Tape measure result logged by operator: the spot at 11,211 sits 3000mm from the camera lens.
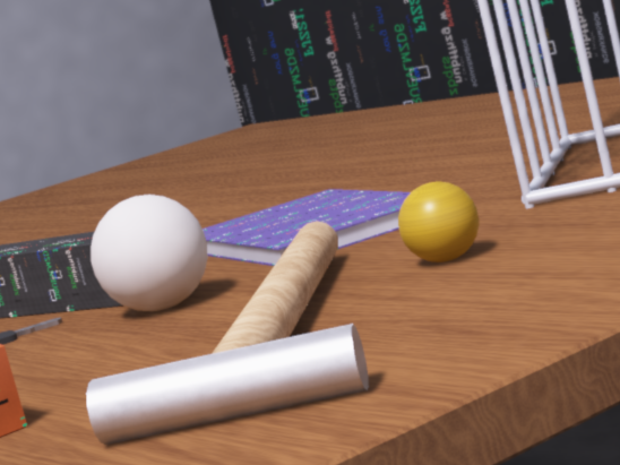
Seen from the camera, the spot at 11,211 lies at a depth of 3000mm.
